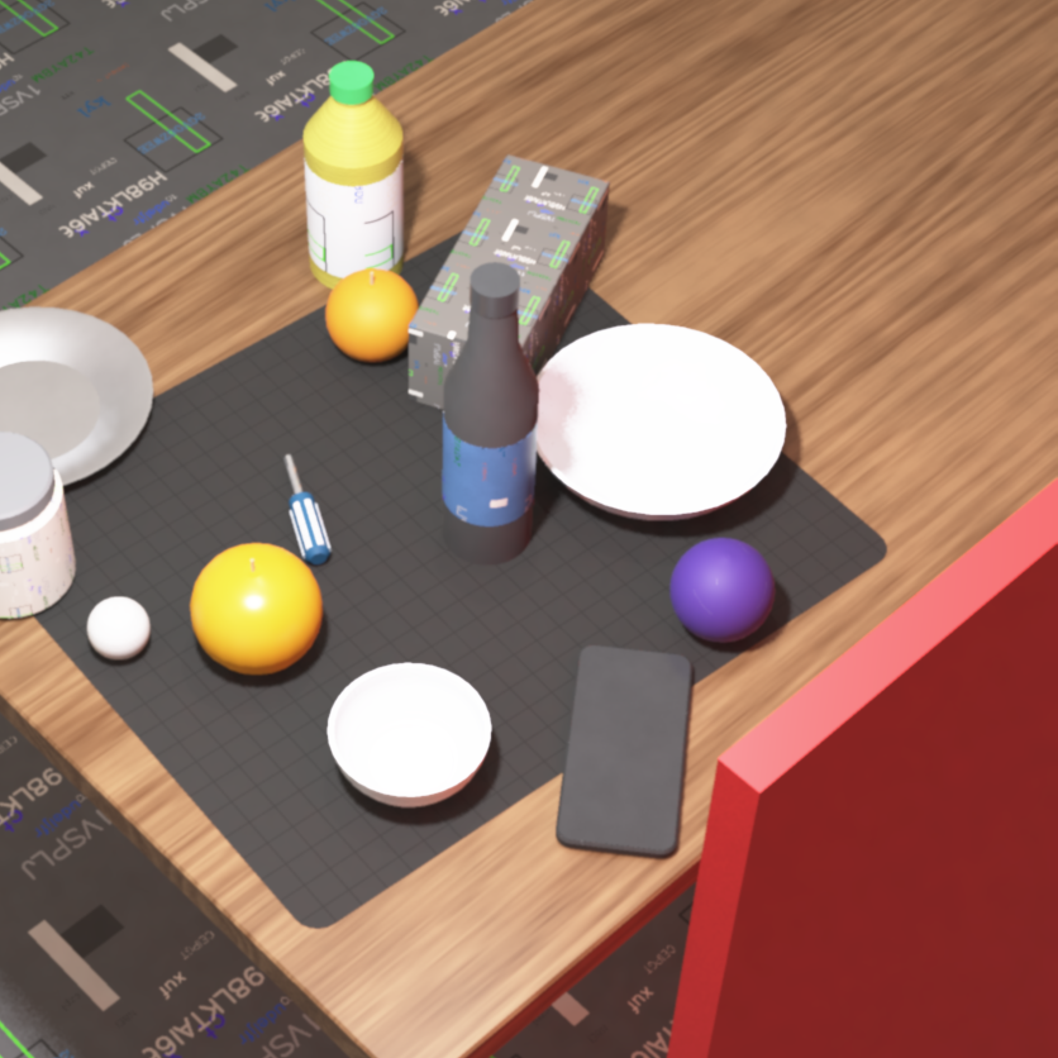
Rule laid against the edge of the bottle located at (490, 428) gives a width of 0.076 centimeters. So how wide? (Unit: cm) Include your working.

0.076 centimeters can't be right, so I'll go by the picture.
Distance ≈ 149.1 cm
Opposite edges: (443, 413), (537, 414)
Size in pixels = √((537 − 443)² + (414 − 413)²) = 94 px
Focal length ≈ 2390 px
Actual size = distance × size in pixels / focal length = 149.1 × 94 / 2390 = 5.9 cm
